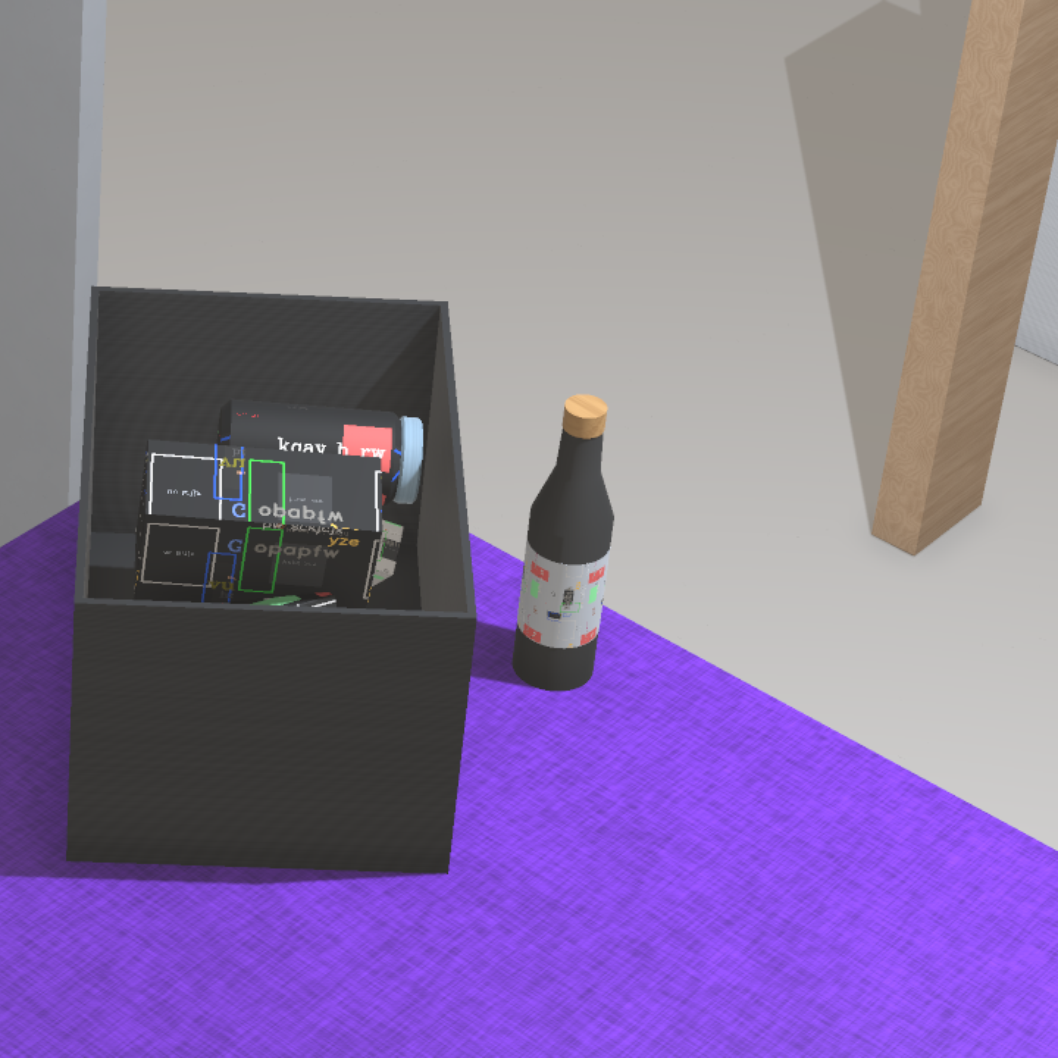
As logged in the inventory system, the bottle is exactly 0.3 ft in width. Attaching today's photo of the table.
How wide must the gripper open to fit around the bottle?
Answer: 0.3 ft
